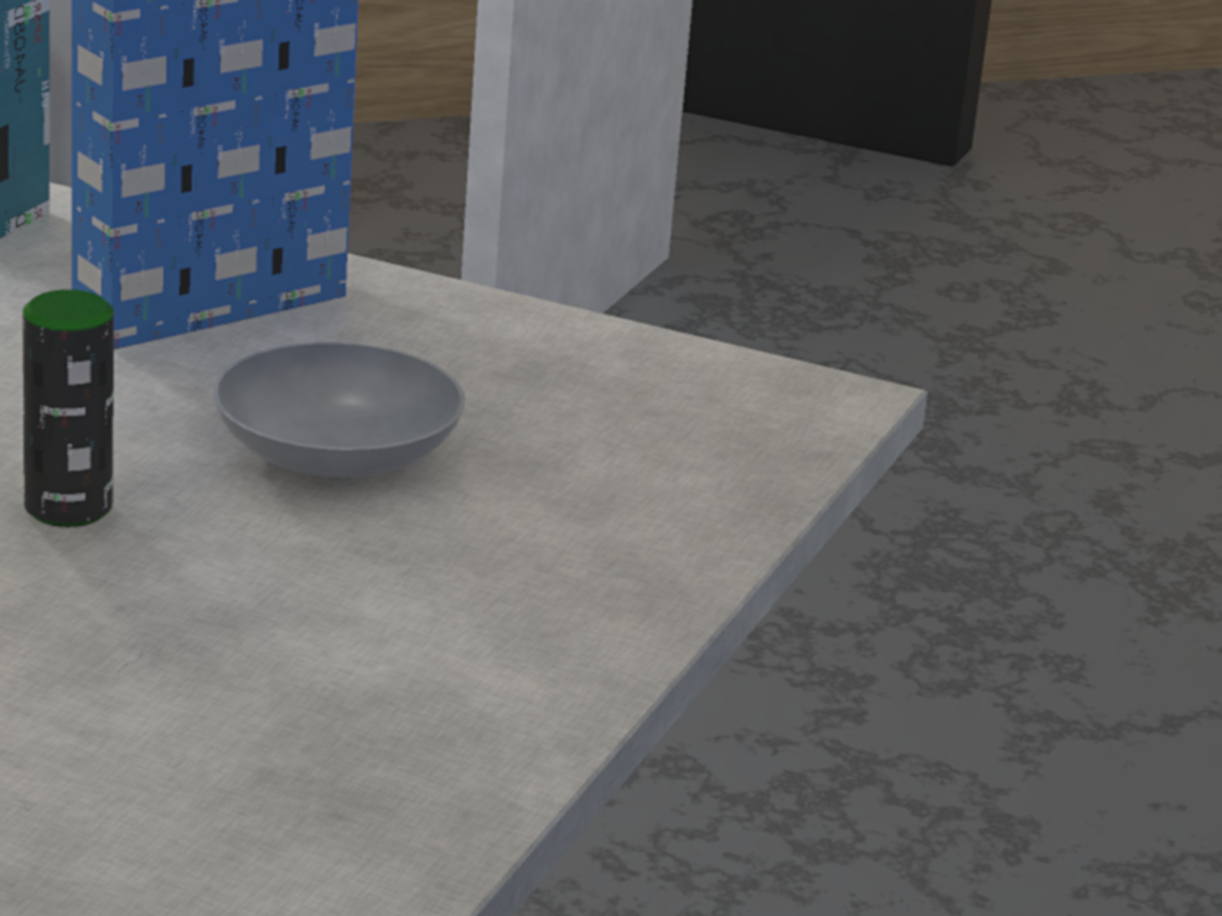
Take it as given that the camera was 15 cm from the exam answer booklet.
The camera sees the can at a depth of 172 cm.
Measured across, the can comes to 5 cm.
